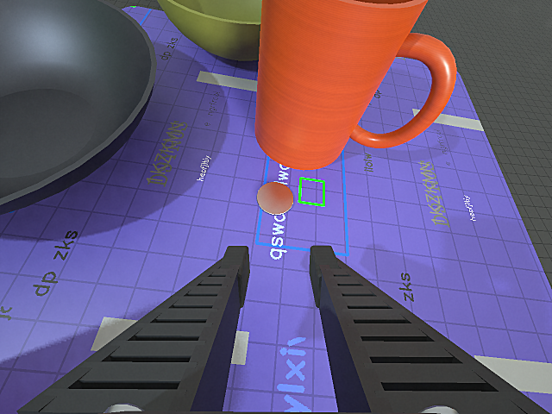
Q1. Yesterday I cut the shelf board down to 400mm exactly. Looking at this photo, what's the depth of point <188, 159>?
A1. Roughly 165mm.

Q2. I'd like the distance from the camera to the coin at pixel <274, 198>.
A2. Roughly 157mm.

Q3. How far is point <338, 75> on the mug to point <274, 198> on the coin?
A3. Roughly 80mm.

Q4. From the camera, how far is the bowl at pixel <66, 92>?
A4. Roughly 173mm.

